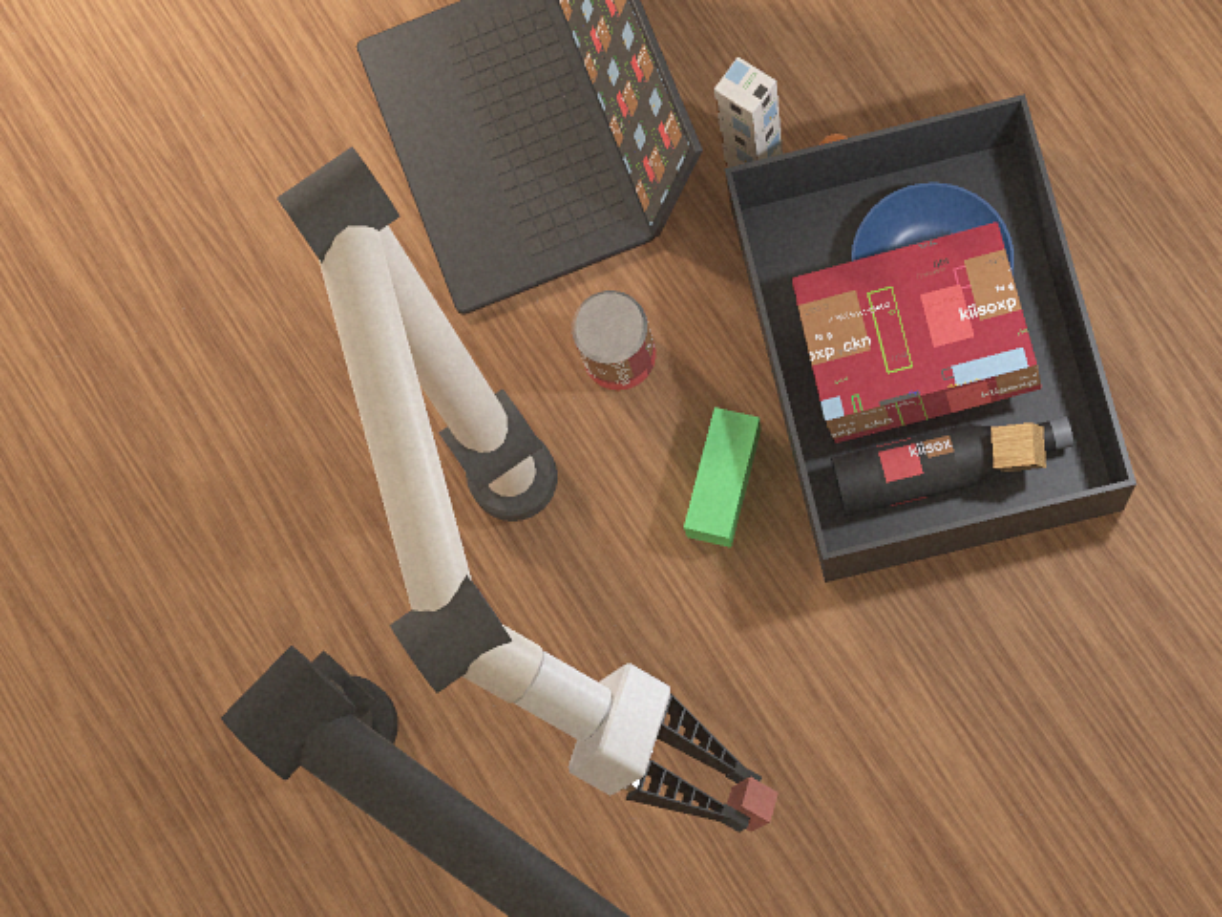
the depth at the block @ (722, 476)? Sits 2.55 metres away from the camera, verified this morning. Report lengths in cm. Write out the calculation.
Distance from the camera ≈ 255.0 cm (your figure)
There's nothing to calculate: the depth is 255.0 cm.
